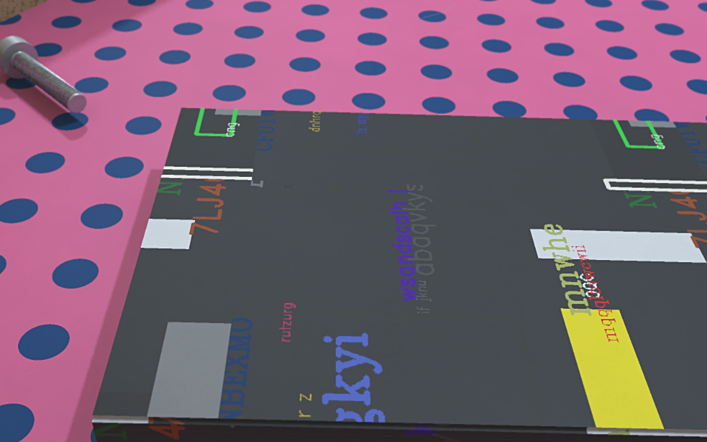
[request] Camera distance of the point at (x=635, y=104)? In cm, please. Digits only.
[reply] 33.4
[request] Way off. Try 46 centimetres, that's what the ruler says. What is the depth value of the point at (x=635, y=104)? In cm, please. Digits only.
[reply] 46
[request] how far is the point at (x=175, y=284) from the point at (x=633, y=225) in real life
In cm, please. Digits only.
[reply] 17.6
